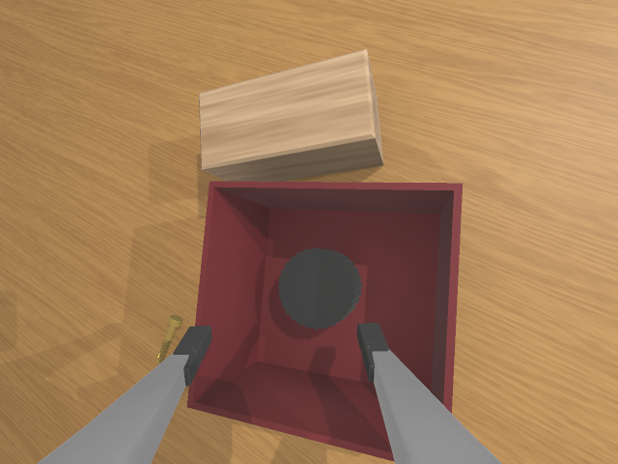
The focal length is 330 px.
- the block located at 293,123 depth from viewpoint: 6.3 in
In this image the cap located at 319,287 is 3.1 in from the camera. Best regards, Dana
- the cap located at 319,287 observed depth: 3.1 in
